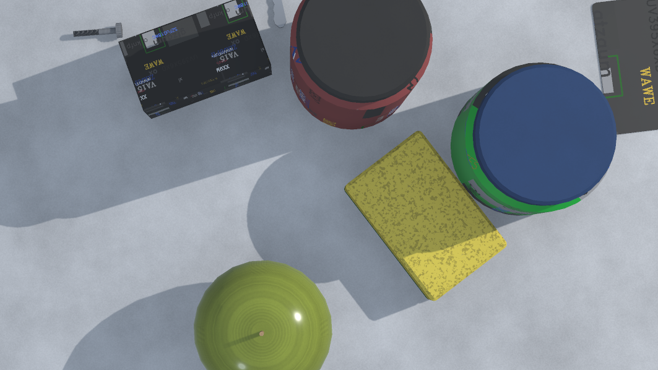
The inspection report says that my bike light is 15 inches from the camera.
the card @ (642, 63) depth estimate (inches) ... 35
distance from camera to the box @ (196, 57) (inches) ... 33
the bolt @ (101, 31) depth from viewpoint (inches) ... 35
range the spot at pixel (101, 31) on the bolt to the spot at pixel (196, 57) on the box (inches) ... 3
